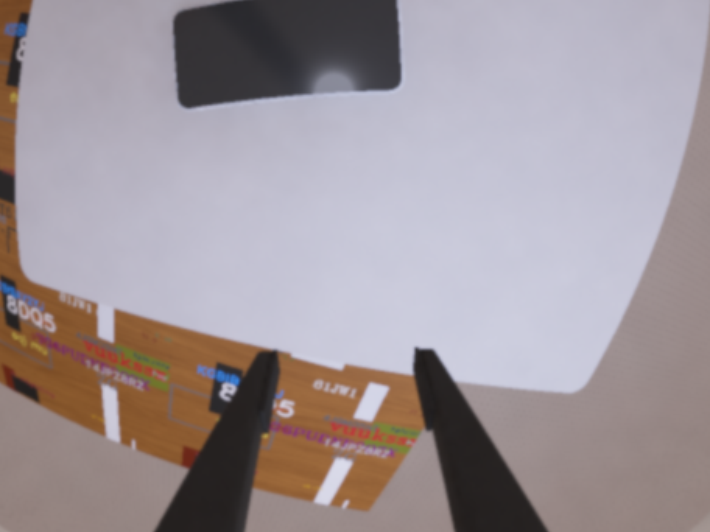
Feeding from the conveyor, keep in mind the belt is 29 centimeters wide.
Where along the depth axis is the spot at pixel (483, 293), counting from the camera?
Its depth is about 30.5 centimeters.

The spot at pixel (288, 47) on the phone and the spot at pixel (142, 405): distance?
Just about 35.3 centimeters.

